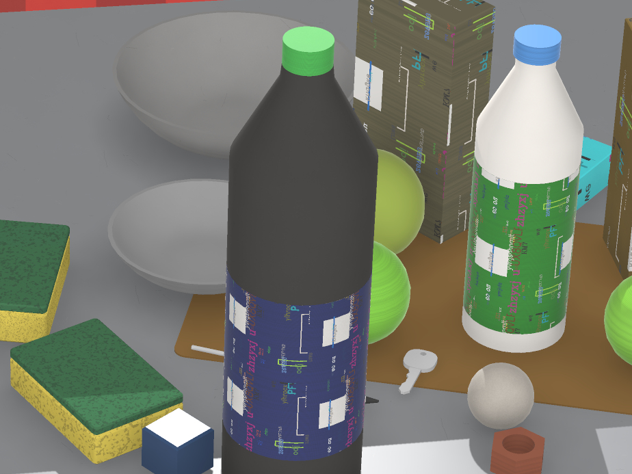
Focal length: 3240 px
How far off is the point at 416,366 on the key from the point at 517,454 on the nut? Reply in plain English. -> About 0.13 meters apart.
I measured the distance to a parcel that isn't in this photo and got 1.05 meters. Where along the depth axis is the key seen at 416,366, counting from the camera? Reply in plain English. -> The key seen at 416,366 sits about 2.13 meters away.
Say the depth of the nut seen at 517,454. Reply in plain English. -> 2.03 meters from the camera.
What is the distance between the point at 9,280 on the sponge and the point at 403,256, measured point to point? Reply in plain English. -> Roughly 0.28 meters in a straight line.
